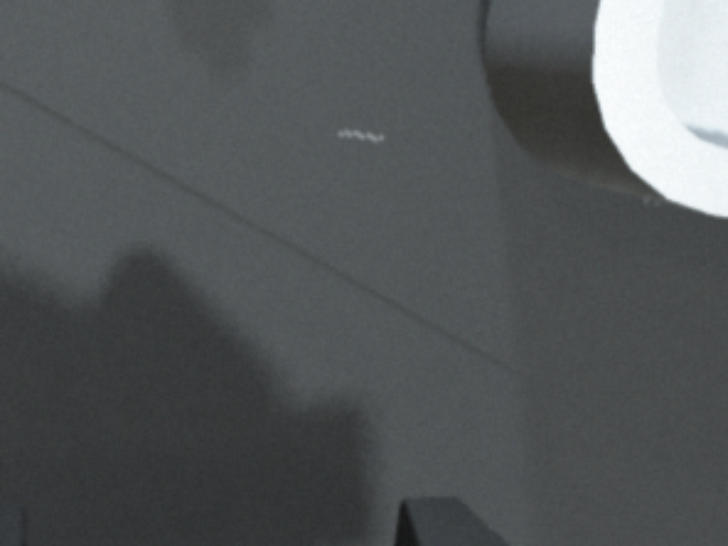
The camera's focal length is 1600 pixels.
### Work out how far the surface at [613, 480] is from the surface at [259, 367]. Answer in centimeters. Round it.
About 5 centimeters

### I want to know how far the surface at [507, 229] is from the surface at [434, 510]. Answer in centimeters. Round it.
About 9 centimeters

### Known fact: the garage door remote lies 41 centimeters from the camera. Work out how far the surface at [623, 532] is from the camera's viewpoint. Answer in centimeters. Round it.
About 23 centimeters

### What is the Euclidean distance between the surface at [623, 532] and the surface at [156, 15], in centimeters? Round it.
About 9 centimeters

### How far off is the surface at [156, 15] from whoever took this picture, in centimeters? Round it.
About 19 centimeters

